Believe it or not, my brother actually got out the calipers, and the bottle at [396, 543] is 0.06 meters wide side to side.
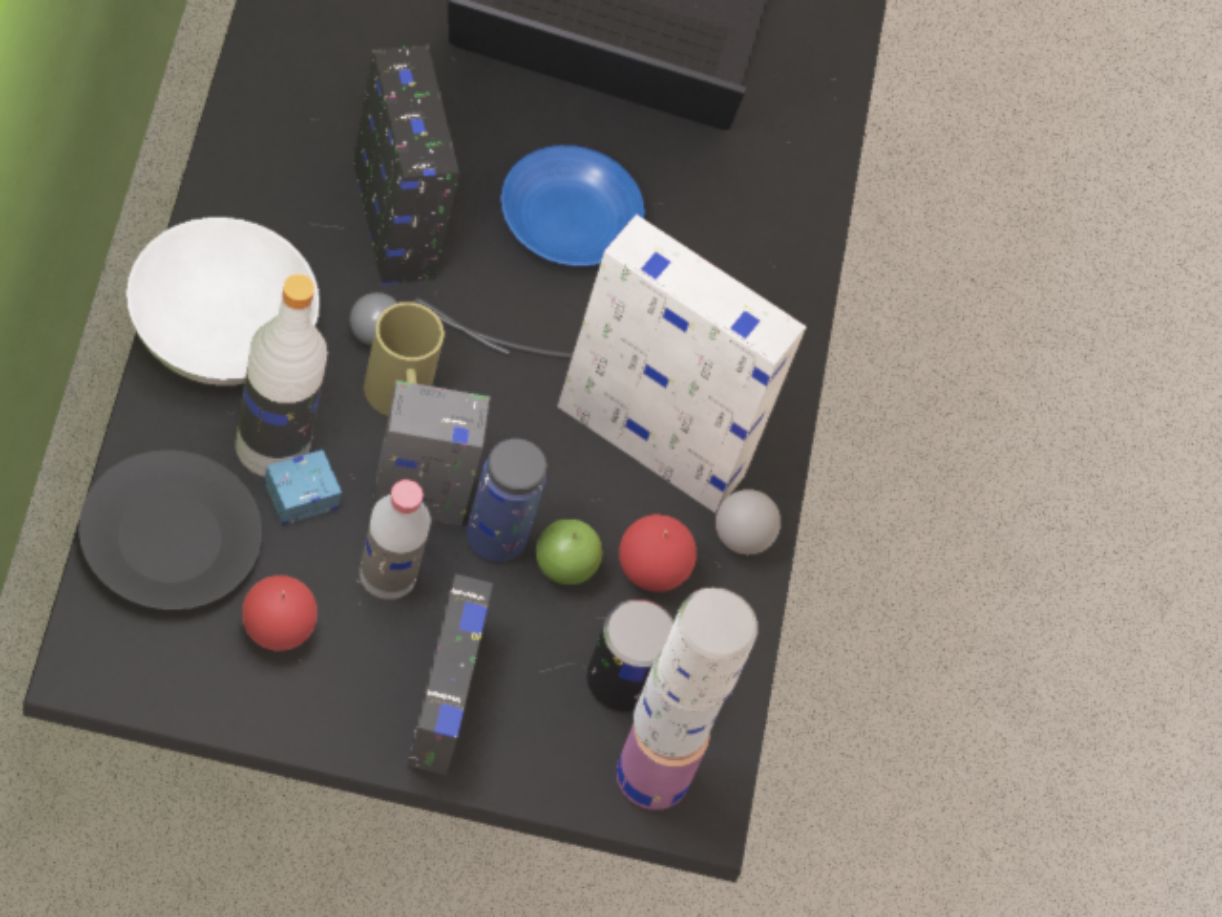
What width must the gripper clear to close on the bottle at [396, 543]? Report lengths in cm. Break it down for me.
True span = 6.0 cm, as given
So the width is 6.0 cm.
